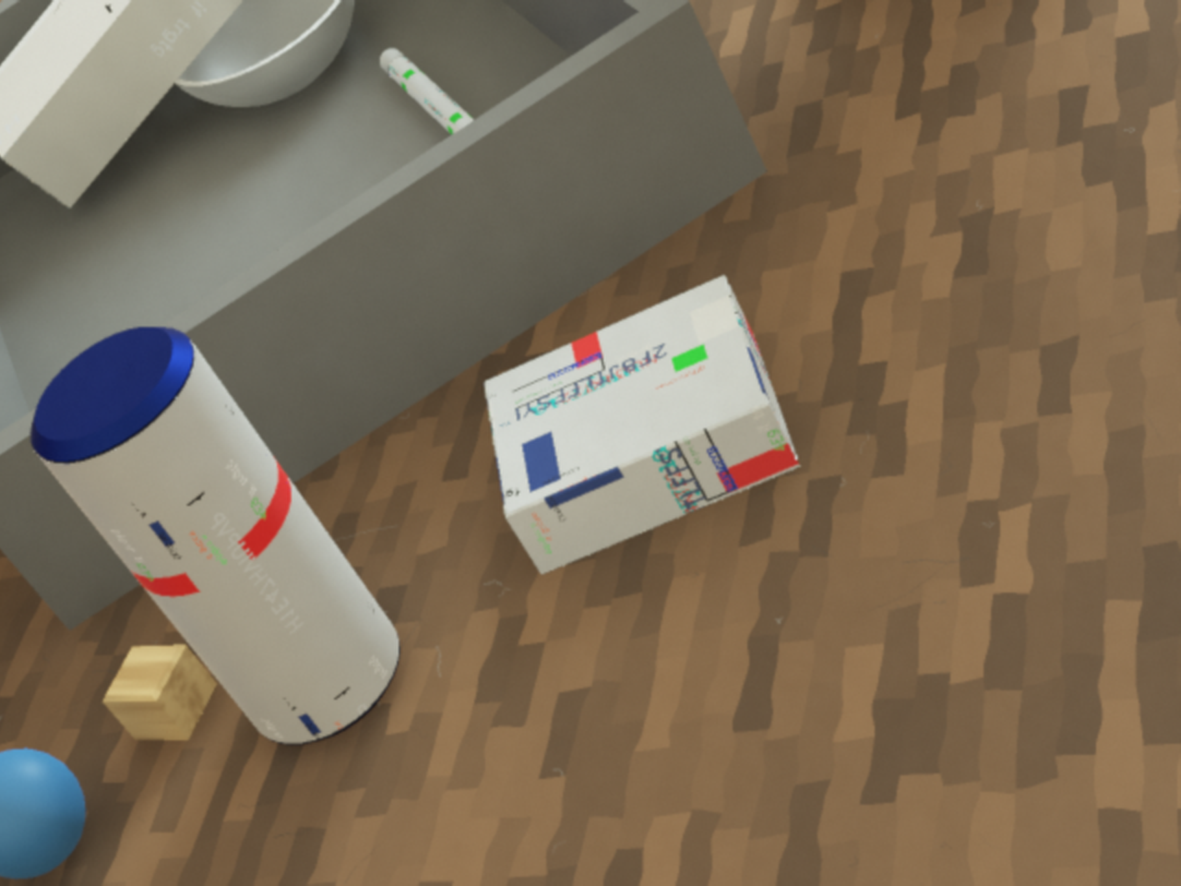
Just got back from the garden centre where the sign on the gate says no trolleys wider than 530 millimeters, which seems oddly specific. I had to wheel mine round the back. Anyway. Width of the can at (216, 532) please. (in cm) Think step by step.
Distance from the camera ~ 58.2 cm
Edges: (148, 593), (288, 482)
Size in the image = sqrt((288 - 148)**2 + (593 - 482)**2) = 179 px
Focal length ~ 2020 px
True size = distance from the camera * size in the image / focal length = 58.2 * 179 / 2020 = 5.2 cm
